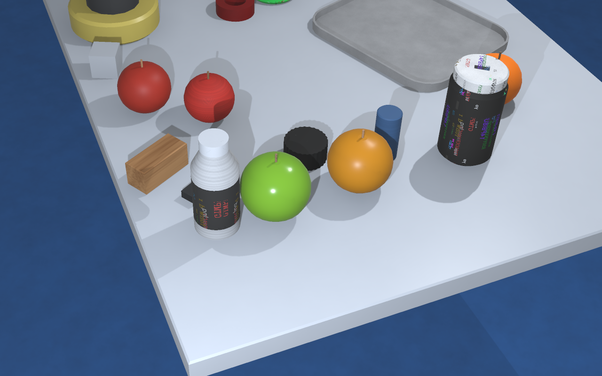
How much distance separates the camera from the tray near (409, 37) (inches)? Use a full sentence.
The tray near (409, 37) has a depth from the camera of 46.4 inches.
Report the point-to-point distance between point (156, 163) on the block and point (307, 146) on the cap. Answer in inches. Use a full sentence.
A string stretched from point (156, 163) on the block to point (307, 146) on the cap would measure 6.8 inches.
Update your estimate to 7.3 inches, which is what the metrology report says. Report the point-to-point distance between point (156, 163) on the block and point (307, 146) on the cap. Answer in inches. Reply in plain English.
Straight-line distance, point (156, 163) on the block to point (307, 146) on the cap: 7.3 inches.
